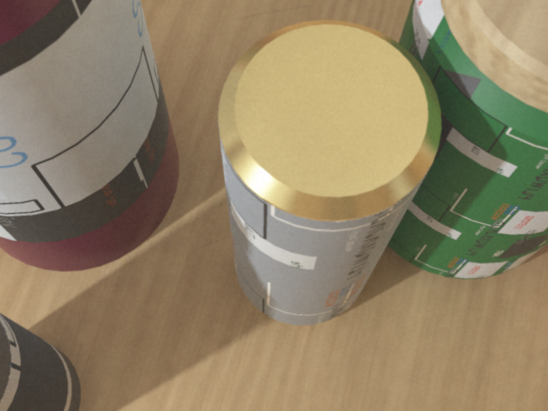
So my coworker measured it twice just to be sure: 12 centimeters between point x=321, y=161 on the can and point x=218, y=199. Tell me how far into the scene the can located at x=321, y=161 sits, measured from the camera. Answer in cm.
13.8 centimeters

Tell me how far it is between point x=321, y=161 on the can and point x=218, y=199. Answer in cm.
12 centimeters

